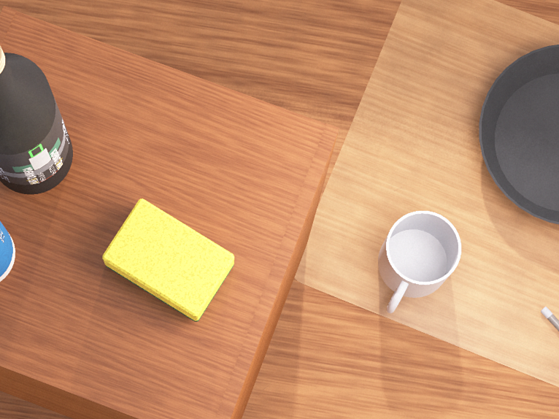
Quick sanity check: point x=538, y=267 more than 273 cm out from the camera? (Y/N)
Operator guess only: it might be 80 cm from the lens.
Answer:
N
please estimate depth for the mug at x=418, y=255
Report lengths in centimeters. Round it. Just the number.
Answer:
199
